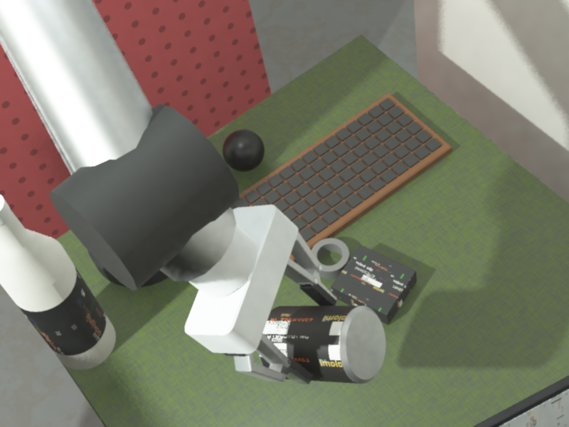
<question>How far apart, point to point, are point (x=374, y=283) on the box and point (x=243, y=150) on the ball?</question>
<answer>258 mm</answer>
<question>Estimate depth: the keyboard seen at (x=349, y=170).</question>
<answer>1266 mm</answer>
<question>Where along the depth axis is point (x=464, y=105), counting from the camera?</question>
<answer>1533 mm</answer>
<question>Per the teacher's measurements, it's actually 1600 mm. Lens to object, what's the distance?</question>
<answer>1600 mm</answer>
